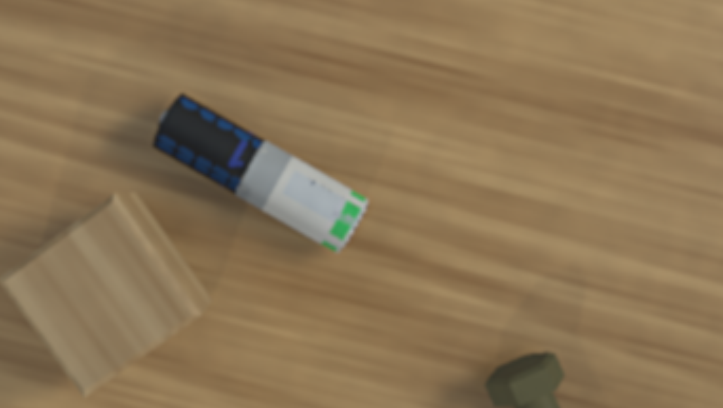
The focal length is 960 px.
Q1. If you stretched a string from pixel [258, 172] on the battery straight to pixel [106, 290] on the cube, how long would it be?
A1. Approx. 44 millimeters

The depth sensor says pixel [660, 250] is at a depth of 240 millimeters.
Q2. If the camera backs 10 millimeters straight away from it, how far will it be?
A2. 250 millimeters

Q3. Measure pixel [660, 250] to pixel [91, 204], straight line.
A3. Approx. 137 millimeters

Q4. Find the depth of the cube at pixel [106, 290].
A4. Approx. 199 millimeters

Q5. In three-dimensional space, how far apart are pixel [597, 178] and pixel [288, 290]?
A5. Approx. 78 millimeters

